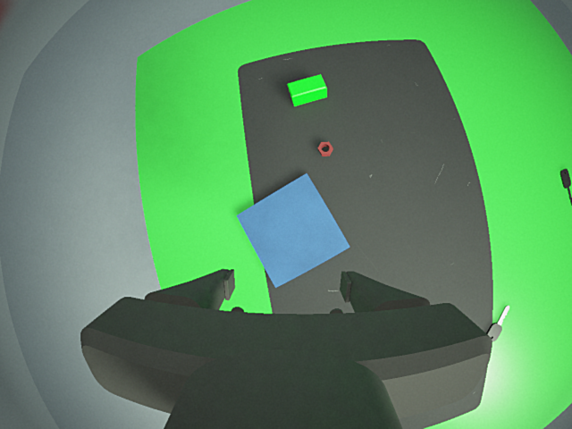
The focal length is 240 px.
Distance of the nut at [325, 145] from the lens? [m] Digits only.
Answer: 0.231
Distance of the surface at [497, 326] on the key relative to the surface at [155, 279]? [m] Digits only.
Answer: 1.365
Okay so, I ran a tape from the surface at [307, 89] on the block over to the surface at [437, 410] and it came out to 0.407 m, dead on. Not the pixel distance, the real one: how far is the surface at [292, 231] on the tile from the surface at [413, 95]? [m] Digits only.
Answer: 0.202
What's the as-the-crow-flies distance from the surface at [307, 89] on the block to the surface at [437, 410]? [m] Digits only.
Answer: 0.407
